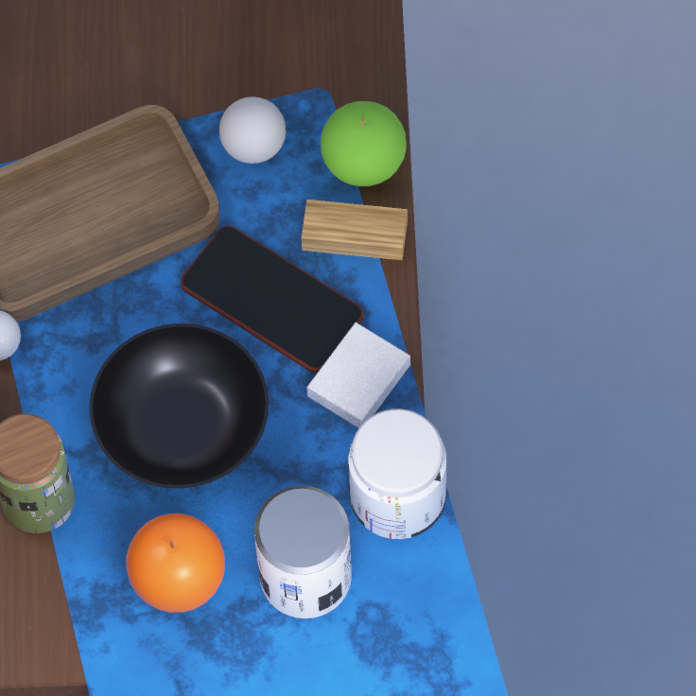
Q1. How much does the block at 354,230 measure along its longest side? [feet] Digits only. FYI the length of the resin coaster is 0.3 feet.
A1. 0.3

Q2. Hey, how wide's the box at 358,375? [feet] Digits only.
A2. 0.2

